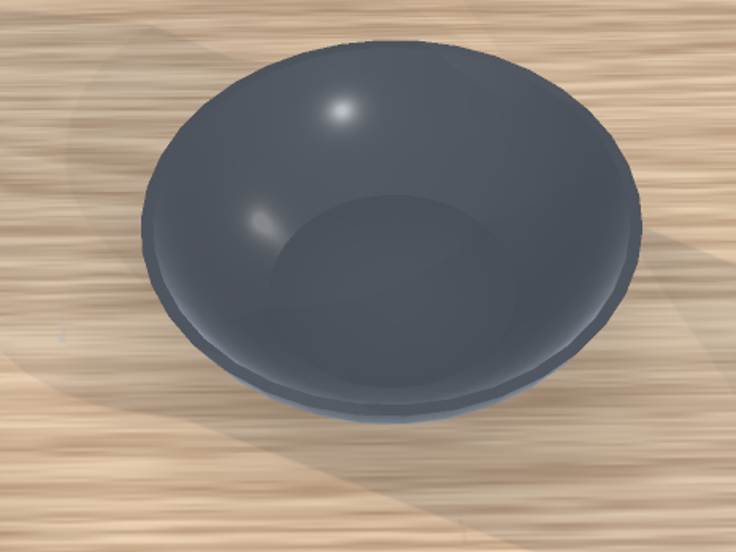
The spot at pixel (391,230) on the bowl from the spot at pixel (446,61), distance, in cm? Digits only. 4.8
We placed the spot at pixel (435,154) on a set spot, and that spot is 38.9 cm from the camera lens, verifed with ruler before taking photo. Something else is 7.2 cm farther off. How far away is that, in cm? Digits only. 46.1
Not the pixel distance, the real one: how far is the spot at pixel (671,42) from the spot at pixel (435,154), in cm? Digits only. 9.5
